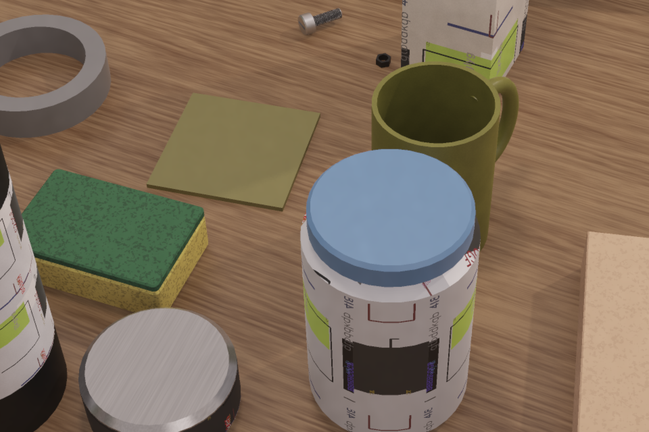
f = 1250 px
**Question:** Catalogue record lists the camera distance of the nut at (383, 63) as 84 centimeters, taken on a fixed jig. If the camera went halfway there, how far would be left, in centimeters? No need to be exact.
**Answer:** 42

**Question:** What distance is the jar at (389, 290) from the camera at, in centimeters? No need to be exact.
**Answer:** 55

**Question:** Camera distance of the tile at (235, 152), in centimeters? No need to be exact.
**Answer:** 79

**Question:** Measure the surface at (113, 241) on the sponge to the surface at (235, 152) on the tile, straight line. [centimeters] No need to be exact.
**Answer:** 12

